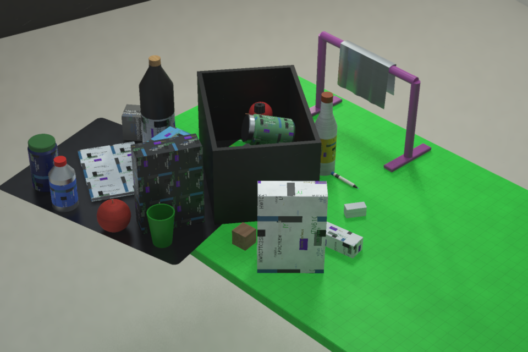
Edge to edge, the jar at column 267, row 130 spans 7 cm.
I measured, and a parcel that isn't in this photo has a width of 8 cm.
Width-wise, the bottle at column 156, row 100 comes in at 9 cm.
